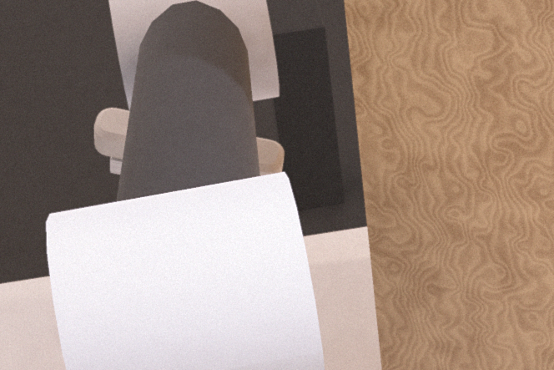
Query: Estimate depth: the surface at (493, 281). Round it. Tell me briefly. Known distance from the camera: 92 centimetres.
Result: Based on your figure, 92 centimetres.
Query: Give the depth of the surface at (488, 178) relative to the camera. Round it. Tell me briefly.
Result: 88 centimetres.
